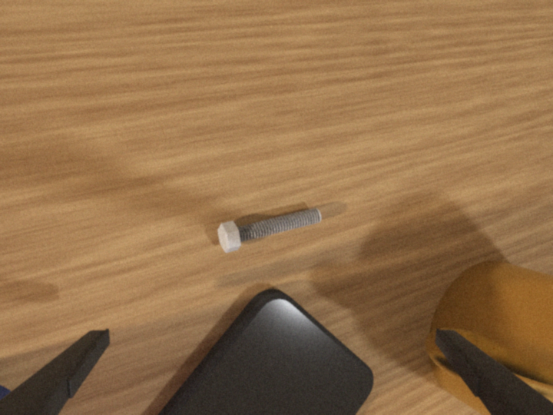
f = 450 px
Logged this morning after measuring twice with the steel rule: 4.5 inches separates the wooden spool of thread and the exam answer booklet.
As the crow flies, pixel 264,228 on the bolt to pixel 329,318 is 2.1 inches.
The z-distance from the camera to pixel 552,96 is 8.9 inches.
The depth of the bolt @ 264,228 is 6.3 inches.
